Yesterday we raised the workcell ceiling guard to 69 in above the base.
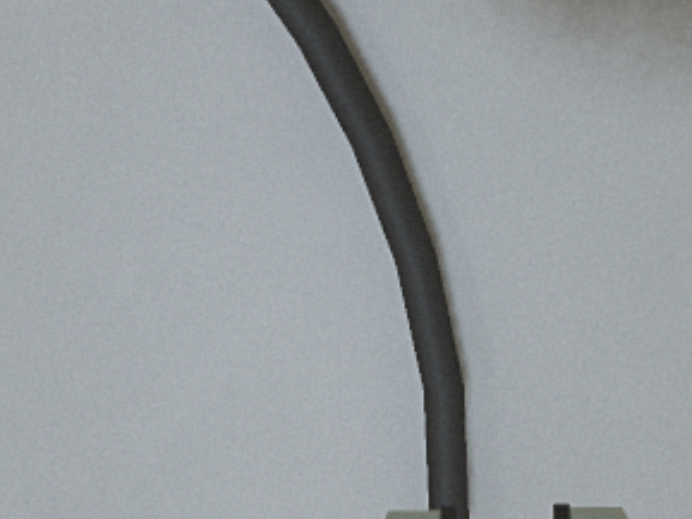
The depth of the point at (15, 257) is 9 in.
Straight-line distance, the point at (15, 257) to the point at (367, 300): 2 in.
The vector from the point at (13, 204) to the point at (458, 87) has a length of 3 in.
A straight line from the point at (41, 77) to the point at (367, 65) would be 2 in long.
